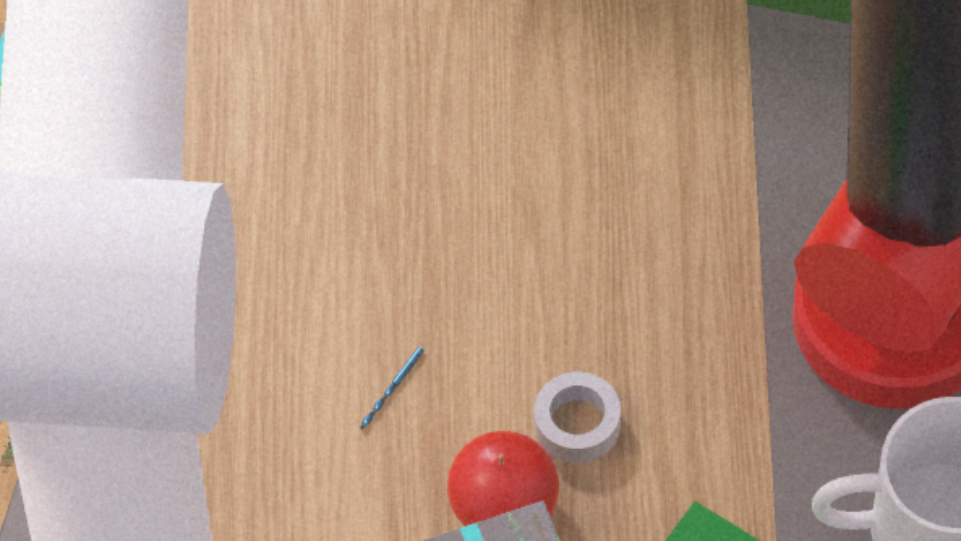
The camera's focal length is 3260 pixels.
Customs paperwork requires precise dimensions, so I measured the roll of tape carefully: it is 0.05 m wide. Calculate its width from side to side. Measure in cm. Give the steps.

Actual size ≈ 5.0 cm, as given
There's nothing to calculate: the width is 5.0 cm.
